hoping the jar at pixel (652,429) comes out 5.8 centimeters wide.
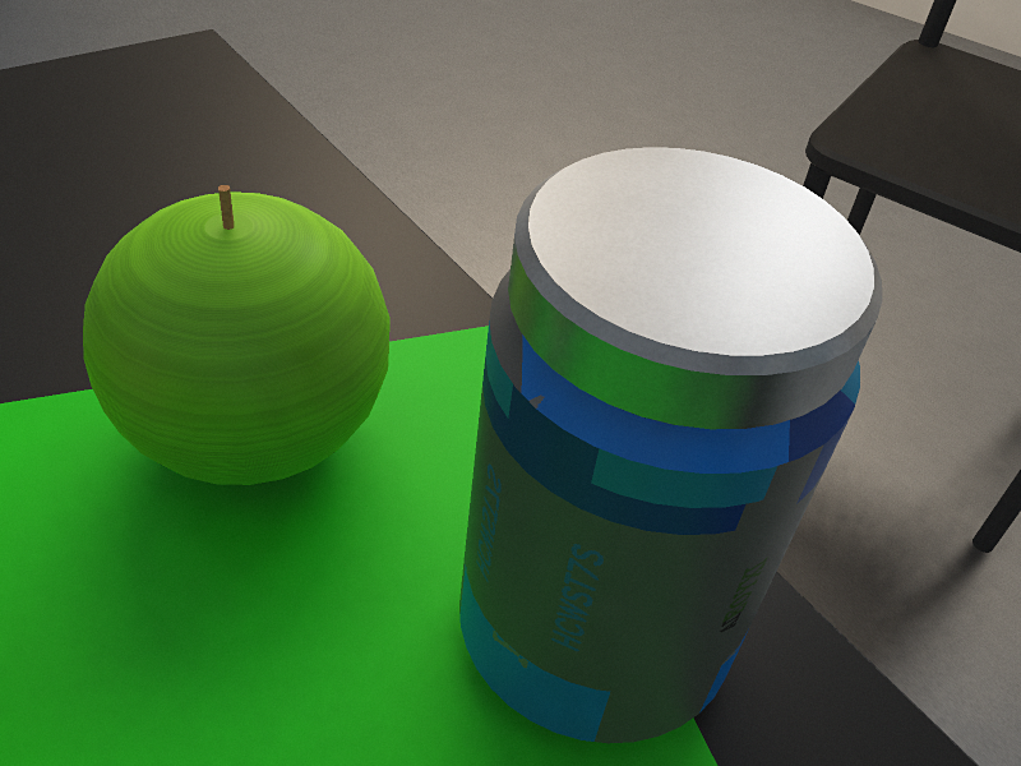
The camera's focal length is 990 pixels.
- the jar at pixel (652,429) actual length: 12.1 centimeters
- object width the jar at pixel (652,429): 5.9 centimeters
